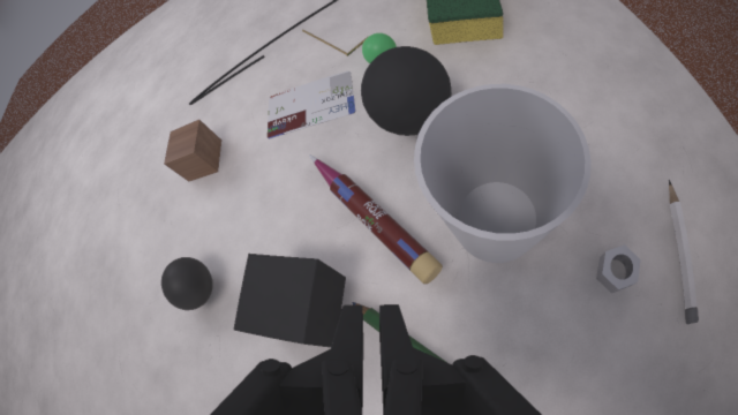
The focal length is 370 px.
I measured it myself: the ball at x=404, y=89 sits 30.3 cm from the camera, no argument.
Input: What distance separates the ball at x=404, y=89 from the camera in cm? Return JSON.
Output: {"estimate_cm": 30.3}
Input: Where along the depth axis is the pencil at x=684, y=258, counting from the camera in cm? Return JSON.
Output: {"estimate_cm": 23.9}
